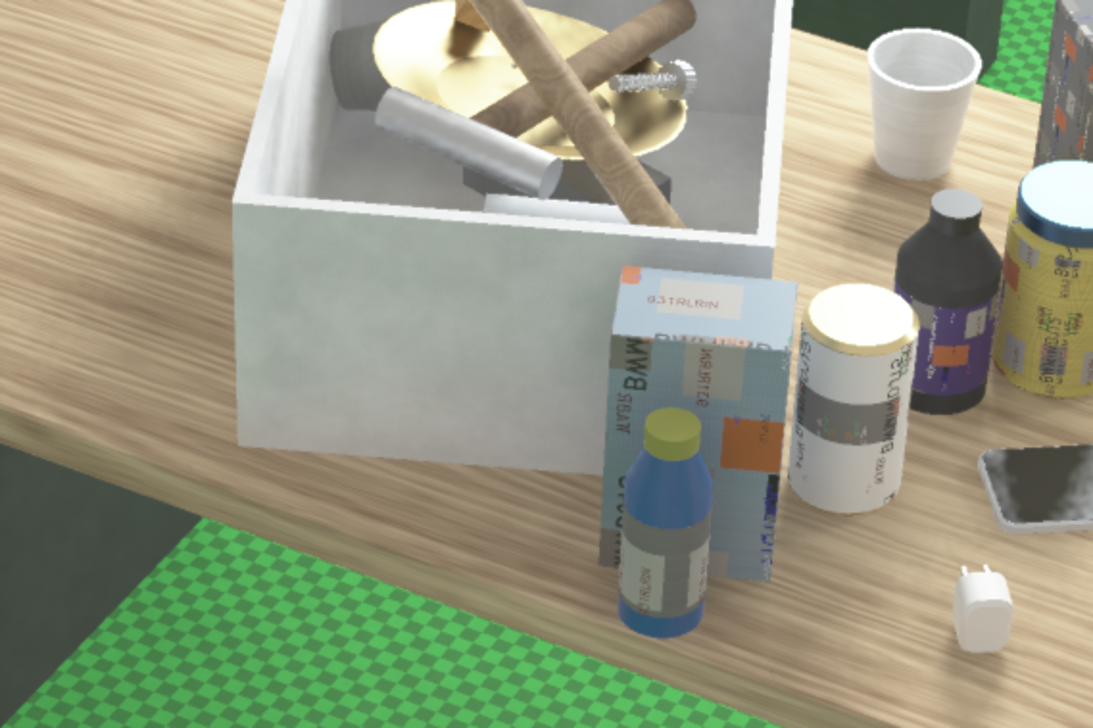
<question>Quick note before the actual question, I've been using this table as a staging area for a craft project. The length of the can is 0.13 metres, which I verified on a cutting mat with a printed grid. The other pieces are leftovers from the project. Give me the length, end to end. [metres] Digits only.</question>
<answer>0.13</answer>
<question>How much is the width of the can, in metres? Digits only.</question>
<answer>0.06</answer>
